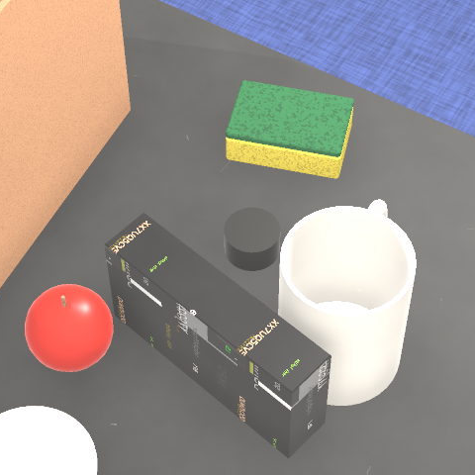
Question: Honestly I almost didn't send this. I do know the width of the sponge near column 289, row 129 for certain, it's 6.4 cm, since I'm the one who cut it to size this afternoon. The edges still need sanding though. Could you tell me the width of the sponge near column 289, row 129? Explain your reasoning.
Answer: Actual size ≈ 6.4 cm (given)
There's nothing to calculate: the width is 6.4 cm.
